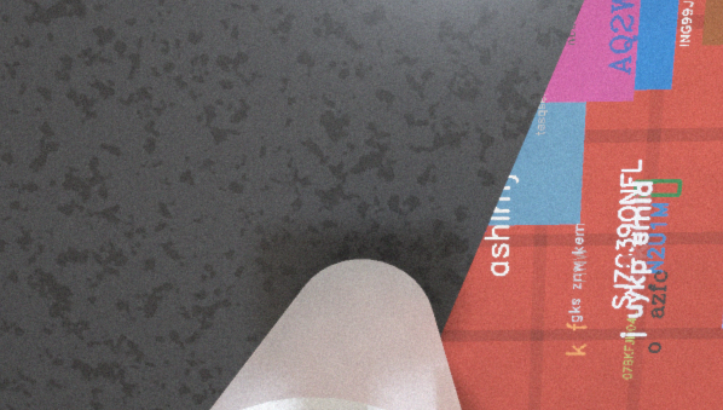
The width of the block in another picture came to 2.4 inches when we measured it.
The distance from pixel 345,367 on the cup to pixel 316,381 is 0.3 inches.
